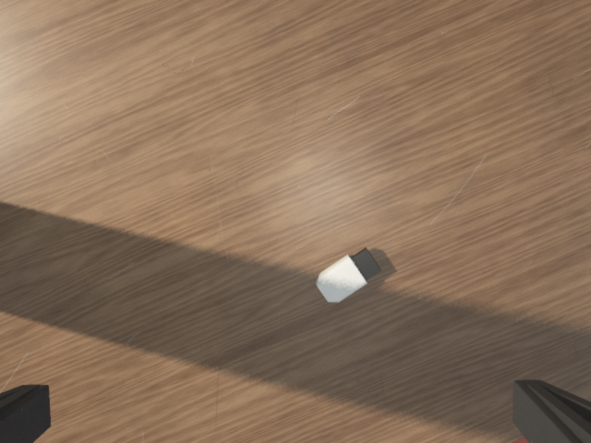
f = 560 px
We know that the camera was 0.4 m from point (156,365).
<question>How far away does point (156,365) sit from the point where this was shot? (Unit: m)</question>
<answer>The camera sees point (156,365) at a depth of 0.4 m.</answer>
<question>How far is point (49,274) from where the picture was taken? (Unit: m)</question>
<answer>Measured from the camera, point (49,274) is 0.394 m away.</answer>
